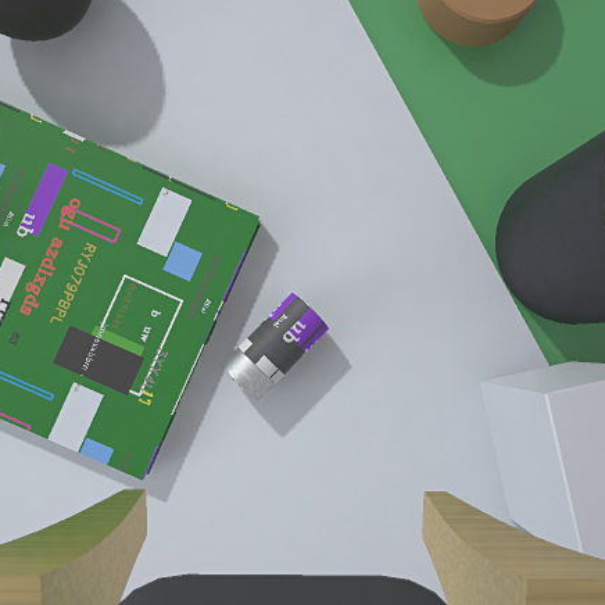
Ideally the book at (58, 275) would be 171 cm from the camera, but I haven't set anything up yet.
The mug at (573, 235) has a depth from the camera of 23 cm.
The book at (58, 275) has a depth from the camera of 28 cm.
